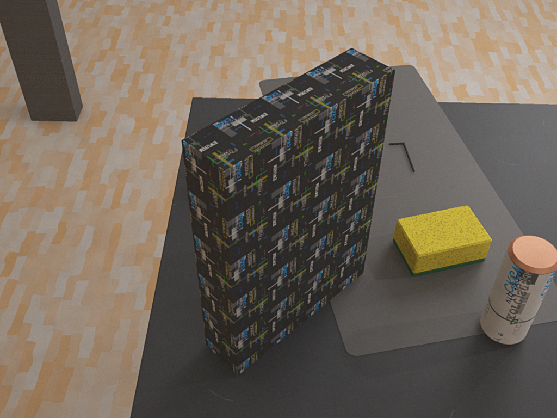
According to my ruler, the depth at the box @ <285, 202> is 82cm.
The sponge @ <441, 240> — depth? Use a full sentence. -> Seen from the camera, the sponge @ <441, 240> lies at a depth of 111.2cm.
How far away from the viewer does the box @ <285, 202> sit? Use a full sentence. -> The camera depth at the box @ <285, 202> is 82cm.
